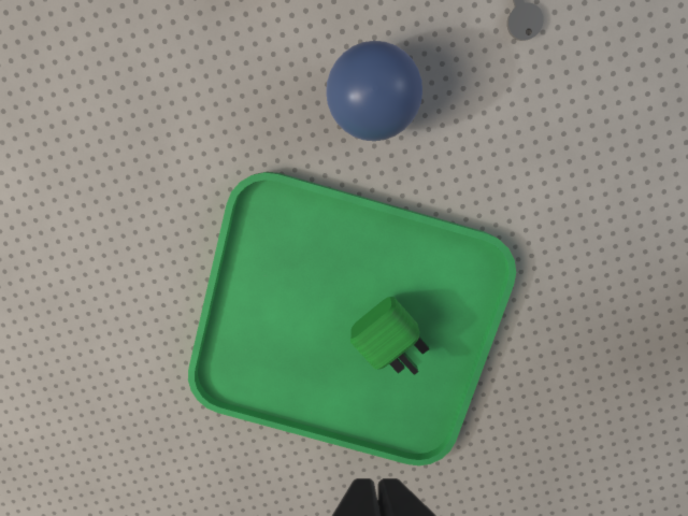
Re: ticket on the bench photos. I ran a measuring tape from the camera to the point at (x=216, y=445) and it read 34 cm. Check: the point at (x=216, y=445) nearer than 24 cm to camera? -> No
